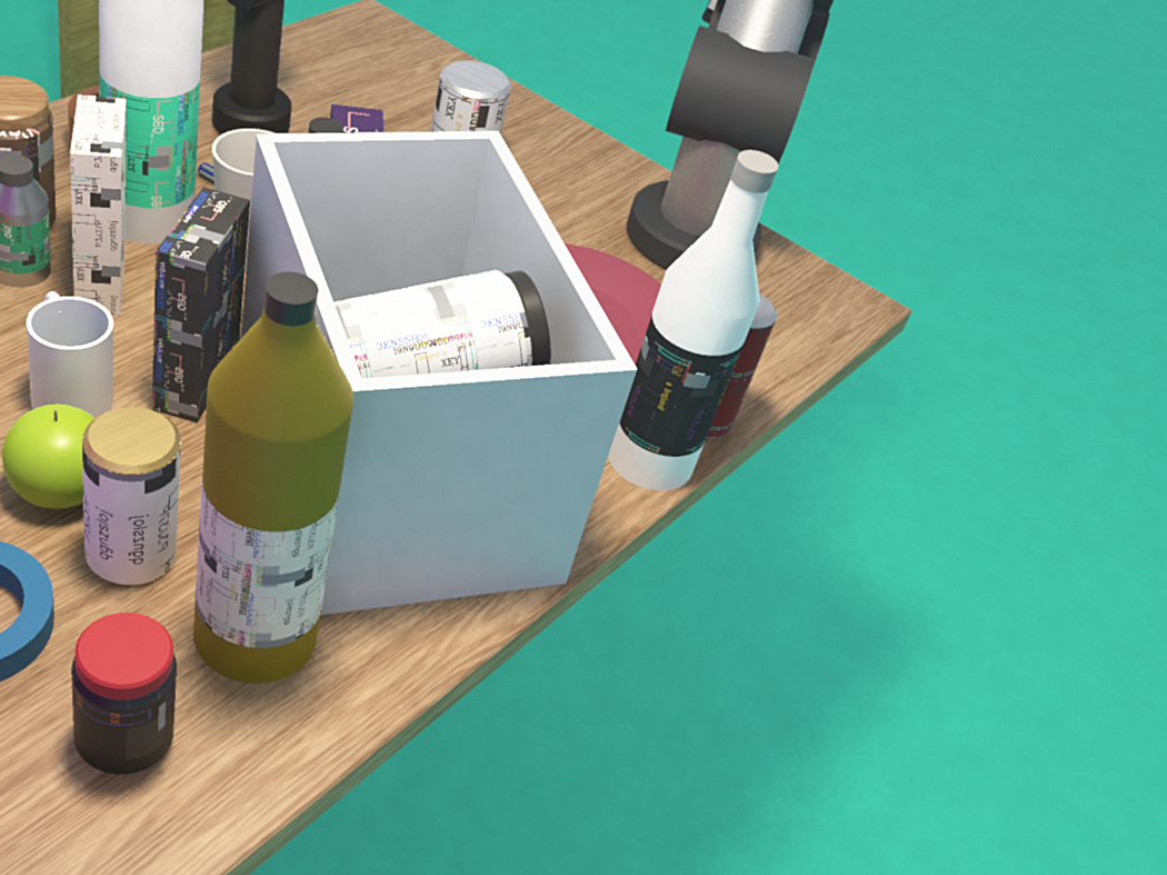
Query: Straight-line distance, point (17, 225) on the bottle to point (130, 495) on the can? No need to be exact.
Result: 37 centimetres
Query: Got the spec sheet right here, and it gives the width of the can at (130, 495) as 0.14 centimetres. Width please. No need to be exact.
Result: It looks closer to 6 centimetres, so I'd double-check that 0.14 centimetres.
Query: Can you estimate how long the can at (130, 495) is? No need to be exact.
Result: 13 centimetres
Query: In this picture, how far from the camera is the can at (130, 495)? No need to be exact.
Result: 93 centimetres
